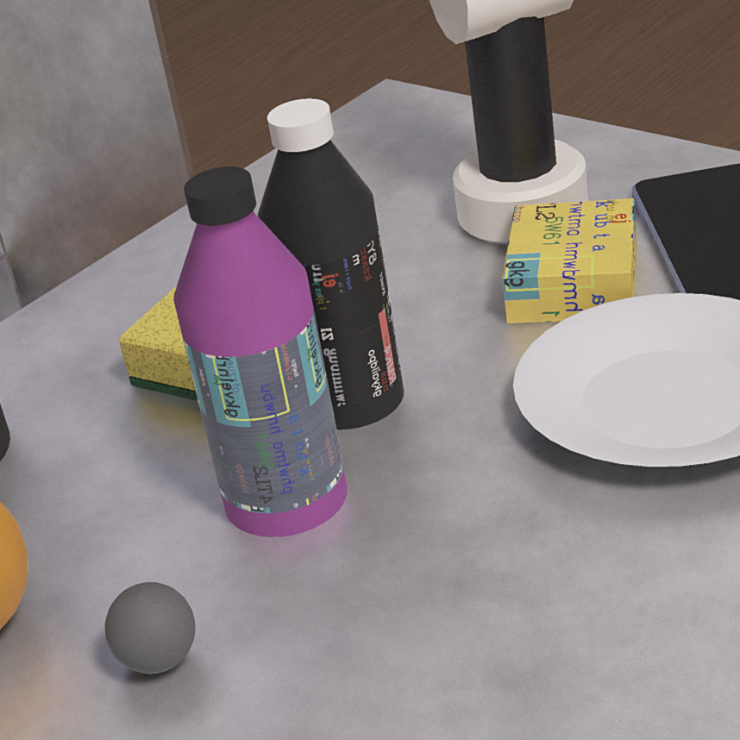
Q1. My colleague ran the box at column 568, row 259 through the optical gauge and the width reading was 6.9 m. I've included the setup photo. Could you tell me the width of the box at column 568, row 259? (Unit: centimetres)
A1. 6.9 m can't be right. It looks like about 6.9 centimetres.

